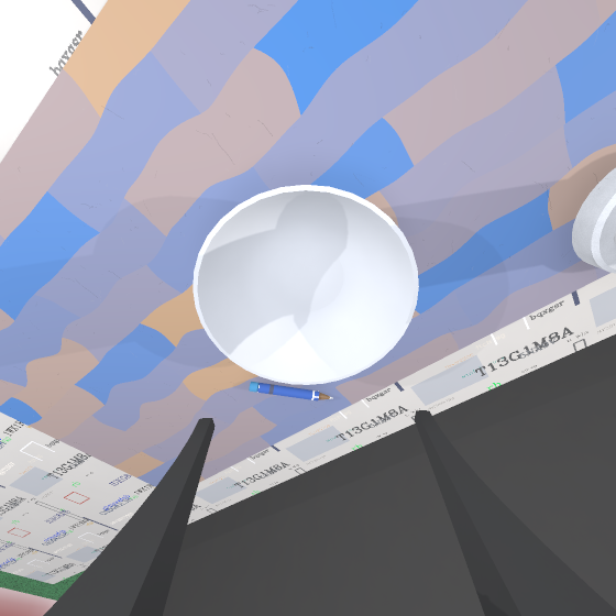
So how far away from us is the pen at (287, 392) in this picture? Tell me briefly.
Looks like 0.289 metres.
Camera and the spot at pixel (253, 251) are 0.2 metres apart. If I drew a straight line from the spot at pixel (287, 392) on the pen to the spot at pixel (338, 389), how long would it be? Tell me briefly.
0.054 metres
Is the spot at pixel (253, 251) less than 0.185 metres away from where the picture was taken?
no
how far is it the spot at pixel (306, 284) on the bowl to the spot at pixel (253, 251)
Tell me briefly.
It comes to 0.049 metres.
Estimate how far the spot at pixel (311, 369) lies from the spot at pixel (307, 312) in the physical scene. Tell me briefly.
Straight line: 0.047 metres.
